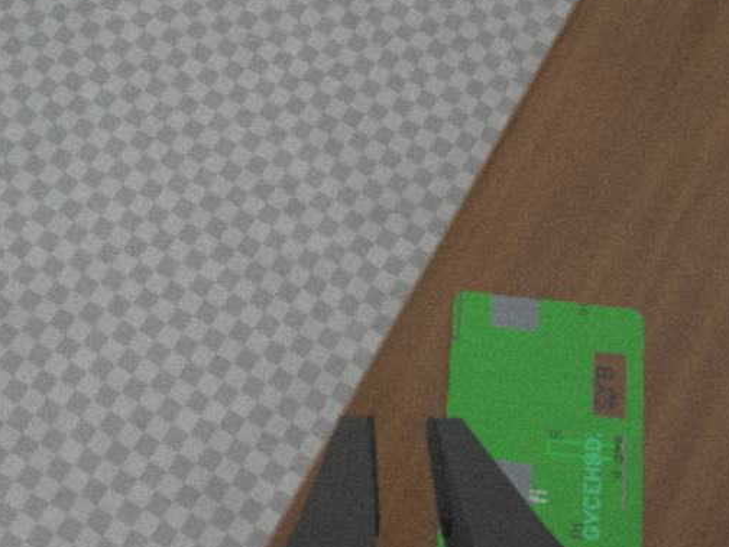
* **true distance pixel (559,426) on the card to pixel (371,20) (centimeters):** 82.9
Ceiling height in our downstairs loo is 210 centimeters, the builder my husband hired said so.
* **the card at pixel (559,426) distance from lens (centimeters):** 17
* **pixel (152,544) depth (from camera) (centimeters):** 73.5
